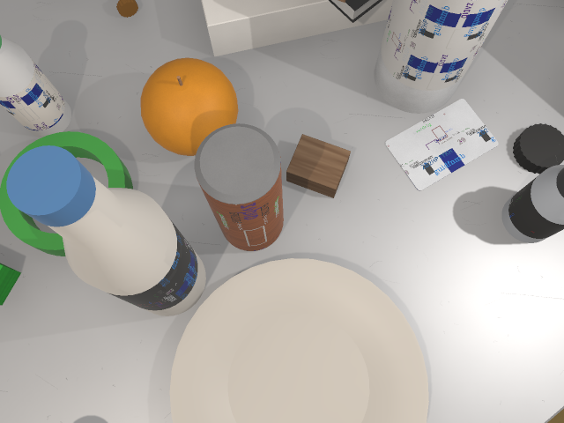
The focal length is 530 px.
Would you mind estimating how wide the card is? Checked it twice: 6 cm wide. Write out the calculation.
Physical size = 6.0 cm (your figure)
No estimate is needed, so the answer is 6.0 cm.
